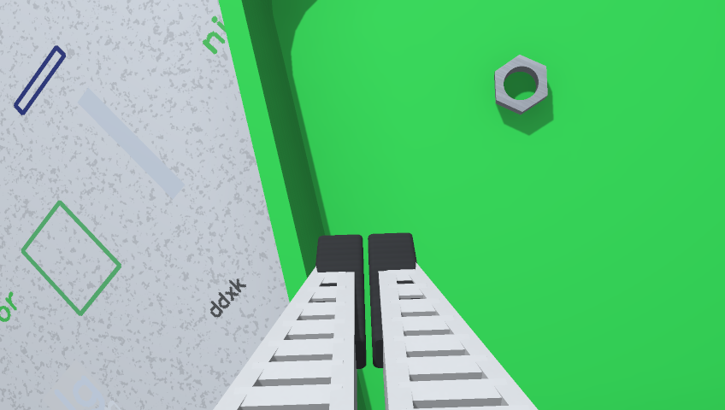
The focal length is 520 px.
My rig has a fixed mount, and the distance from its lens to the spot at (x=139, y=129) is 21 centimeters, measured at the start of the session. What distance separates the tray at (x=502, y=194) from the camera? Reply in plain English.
The distance from the camera to the tray at (x=502, y=194) is 17.7 centimeters.
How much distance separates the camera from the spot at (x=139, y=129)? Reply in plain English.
The camera is separated from the spot at (x=139, y=129) by 21 centimeters.
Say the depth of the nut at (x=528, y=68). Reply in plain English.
Measured from the camera, the nut at (x=528, y=68) is 16.7 centimeters away.
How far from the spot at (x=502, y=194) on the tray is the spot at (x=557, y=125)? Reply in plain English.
As the crow flies, the spot at (x=502, y=194) on the tray to the spot at (x=557, y=125) is 2.8 centimeters.
